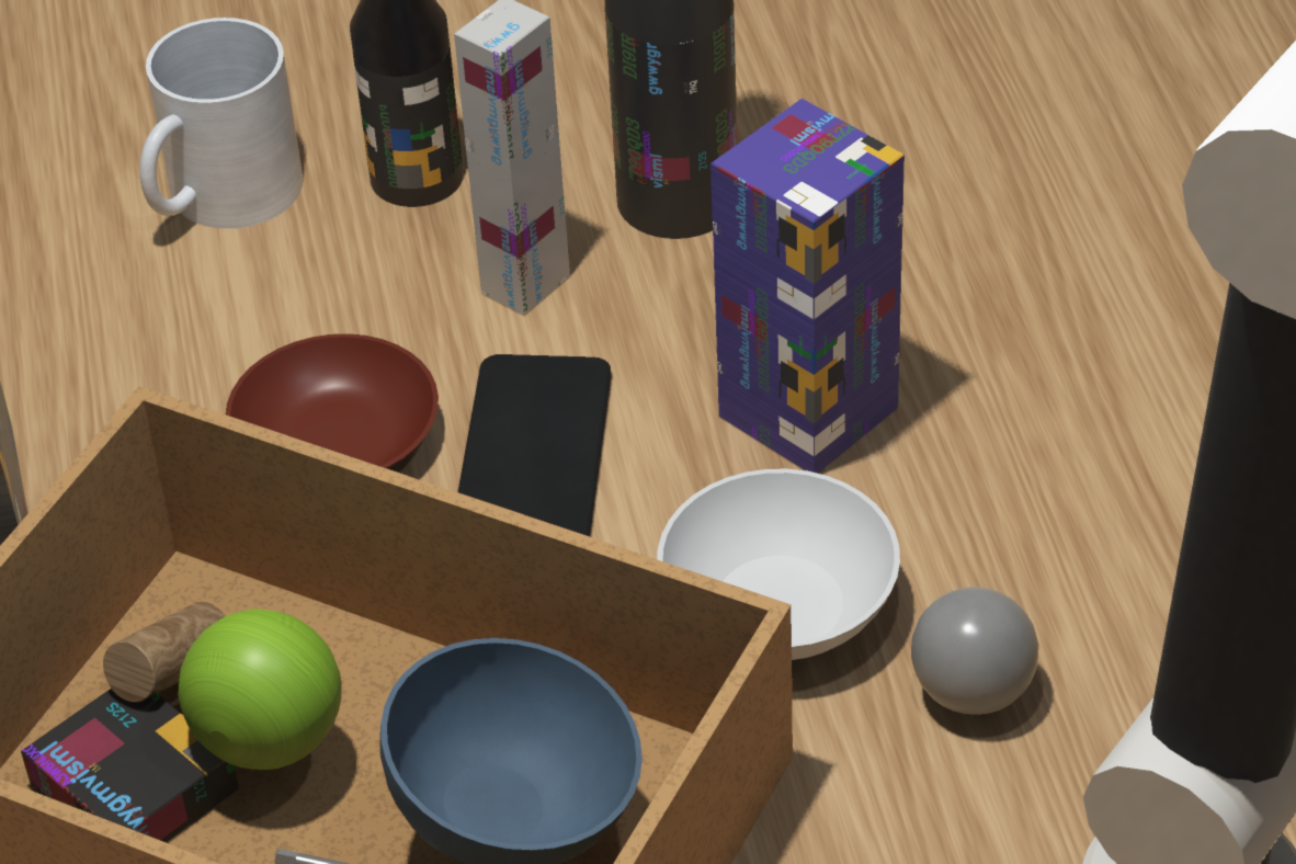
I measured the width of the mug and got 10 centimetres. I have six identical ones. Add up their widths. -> 60 centimetres
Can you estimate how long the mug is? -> 14 centimetres
